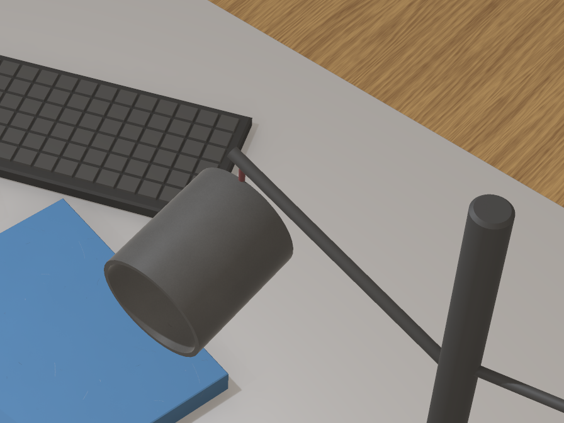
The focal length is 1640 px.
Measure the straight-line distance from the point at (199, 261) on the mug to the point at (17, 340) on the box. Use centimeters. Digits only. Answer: 40.8
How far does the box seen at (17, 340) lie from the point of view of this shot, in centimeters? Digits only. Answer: 127.6
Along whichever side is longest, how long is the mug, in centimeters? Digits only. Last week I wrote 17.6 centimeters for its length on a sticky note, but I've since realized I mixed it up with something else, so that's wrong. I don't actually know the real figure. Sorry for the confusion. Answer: 10.9
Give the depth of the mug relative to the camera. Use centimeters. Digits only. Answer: 90.2
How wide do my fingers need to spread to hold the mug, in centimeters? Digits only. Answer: 7.1
